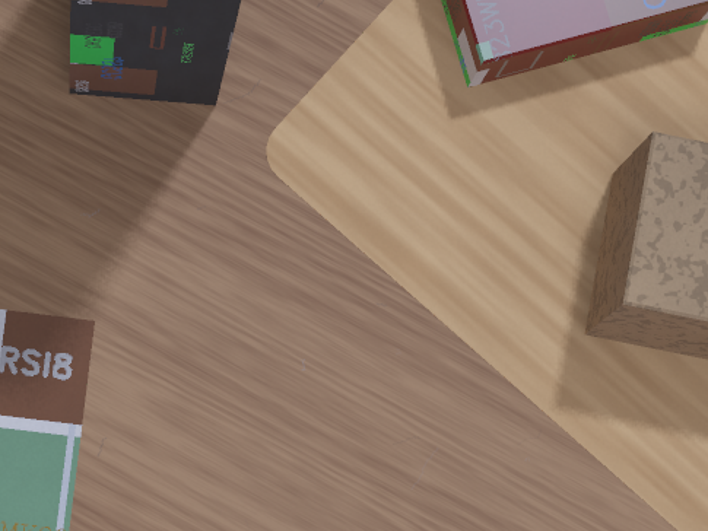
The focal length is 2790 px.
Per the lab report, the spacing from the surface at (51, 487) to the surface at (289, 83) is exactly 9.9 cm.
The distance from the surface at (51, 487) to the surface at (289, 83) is 9.9 cm.
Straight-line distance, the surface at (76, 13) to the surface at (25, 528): 11.3 cm.
